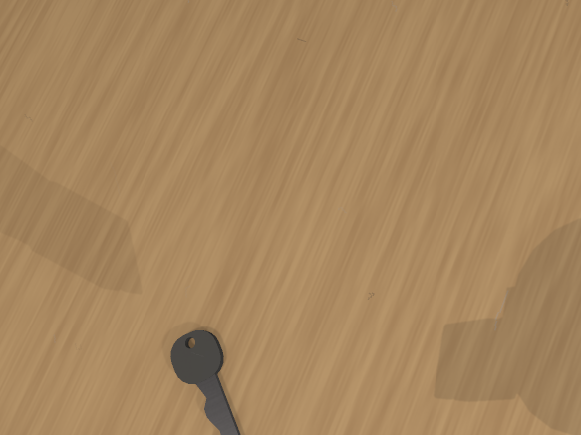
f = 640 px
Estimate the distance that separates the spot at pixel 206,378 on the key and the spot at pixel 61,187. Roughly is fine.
10 centimetres
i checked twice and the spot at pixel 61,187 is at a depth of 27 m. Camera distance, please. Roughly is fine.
27 m can't be right. It looks like about 27 centimetres.
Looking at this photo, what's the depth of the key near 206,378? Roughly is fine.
23 centimetres
